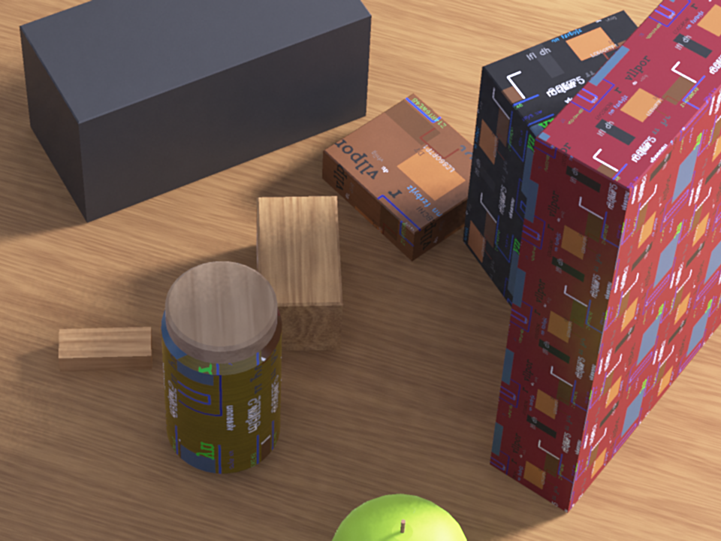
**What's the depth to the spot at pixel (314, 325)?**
1.424 meters.

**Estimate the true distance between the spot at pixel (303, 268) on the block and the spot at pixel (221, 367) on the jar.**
0.135 meters.

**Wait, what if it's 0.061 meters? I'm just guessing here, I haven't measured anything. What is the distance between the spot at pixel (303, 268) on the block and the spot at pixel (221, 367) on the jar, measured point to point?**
0.135 meters.

